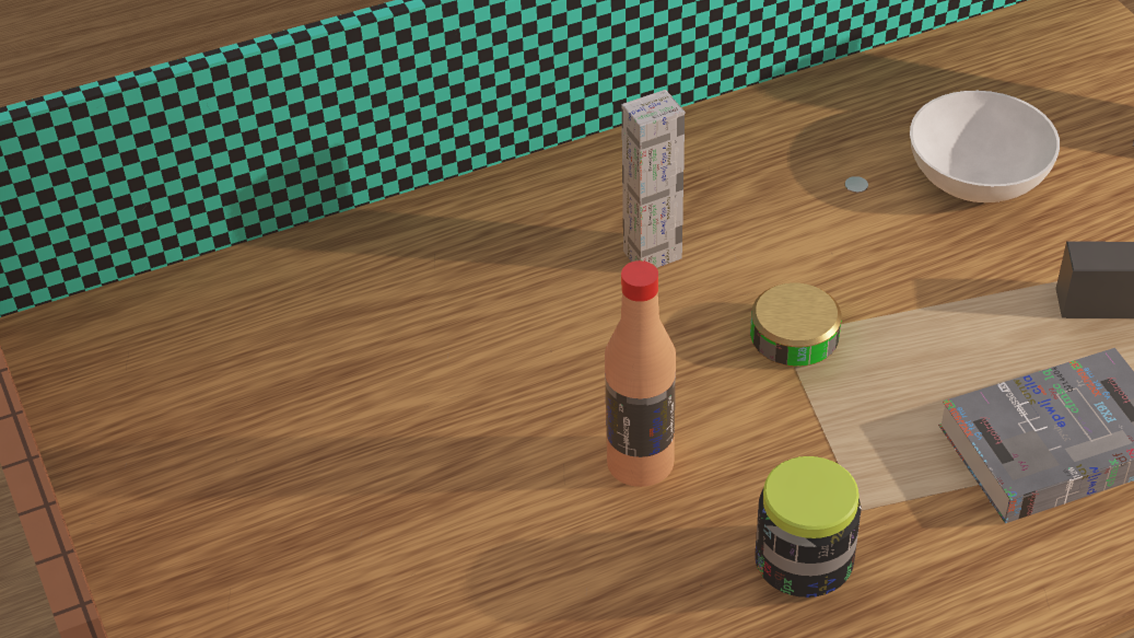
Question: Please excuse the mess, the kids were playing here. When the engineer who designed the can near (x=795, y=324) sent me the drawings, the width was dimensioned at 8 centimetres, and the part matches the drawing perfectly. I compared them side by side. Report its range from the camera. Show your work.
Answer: Real size = 8.0 cm (from the question)
Edge pixels: (750, 325), (840, 325)
Size in the image = 840 - 750 = 90 px
Focal length ≈ 1840 px
Depth = focal length · real size / size in the image = 1840 · 8.0 / 90 = 163.6 cm
